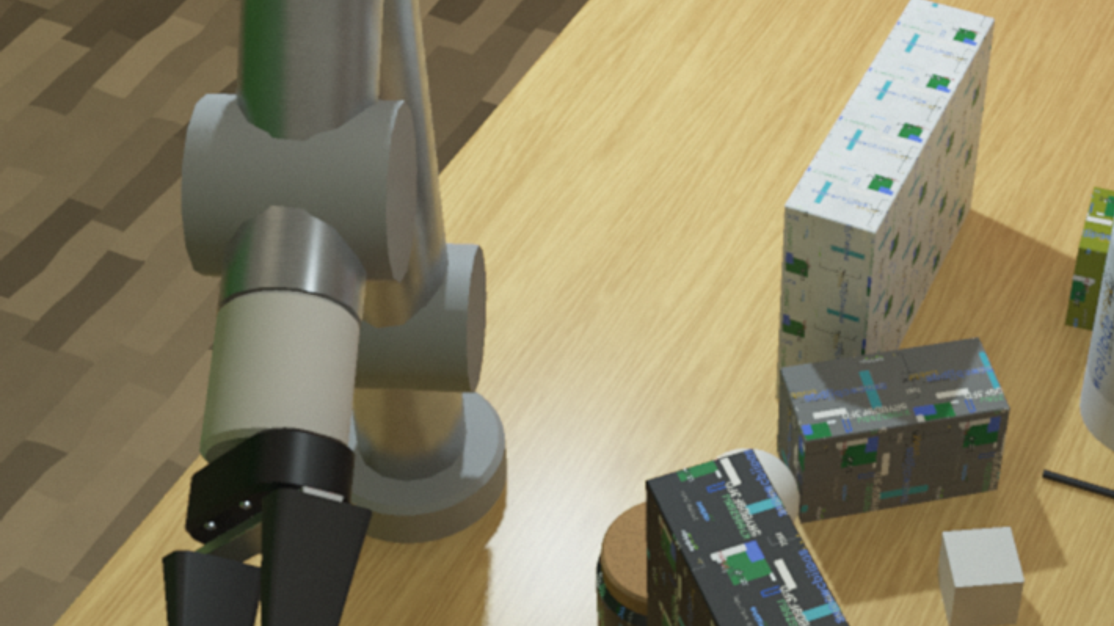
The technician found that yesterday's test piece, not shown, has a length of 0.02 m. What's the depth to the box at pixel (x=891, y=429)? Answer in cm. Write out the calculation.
Actual size: about 15.2 cm
Endpoints: (776, 448), (1010, 409)
Apparent size = sqrt((1010 - 776)^2 + (448 - 409)^2) = 237 px
Focal length: about 2130 px
Distance = focal length * actual size / apparent size = 2130 * 15.2 / 237 = 136.6 cm
